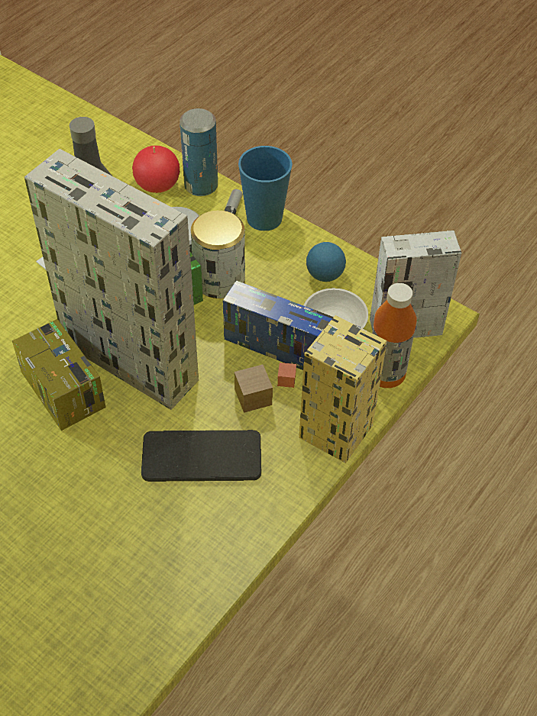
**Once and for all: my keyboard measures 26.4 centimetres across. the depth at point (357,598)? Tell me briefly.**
214.5 centimetres or so.

